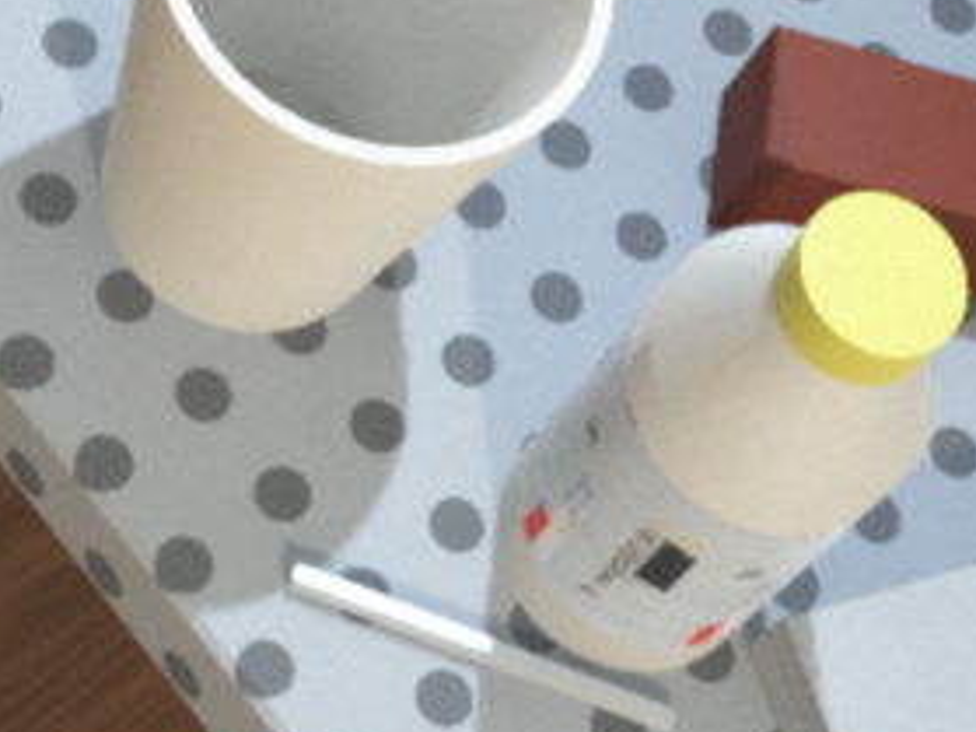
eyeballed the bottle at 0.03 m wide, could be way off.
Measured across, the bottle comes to 0.05 m.
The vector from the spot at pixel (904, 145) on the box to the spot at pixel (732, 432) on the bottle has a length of 0.13 m.
